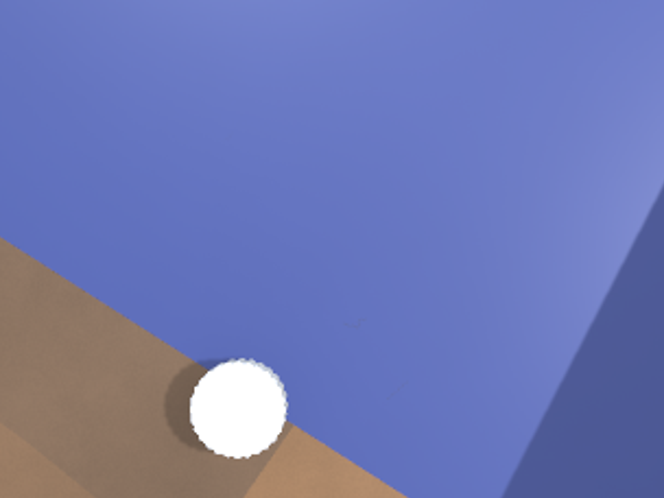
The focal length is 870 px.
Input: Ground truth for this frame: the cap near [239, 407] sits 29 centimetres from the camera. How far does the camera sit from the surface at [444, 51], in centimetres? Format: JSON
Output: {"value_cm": 30.9}
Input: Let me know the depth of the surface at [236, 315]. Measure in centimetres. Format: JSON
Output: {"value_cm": 30.5}
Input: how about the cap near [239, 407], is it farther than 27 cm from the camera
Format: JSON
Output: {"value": true}
